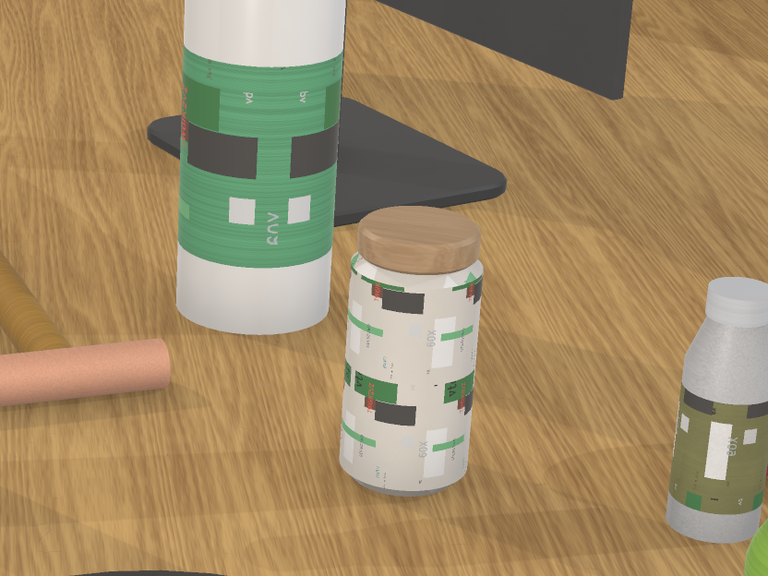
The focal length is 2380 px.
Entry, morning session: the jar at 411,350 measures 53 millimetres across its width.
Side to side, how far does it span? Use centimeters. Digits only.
5.3

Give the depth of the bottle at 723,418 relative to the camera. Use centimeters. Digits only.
93.7

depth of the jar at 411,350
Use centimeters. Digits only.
95.7

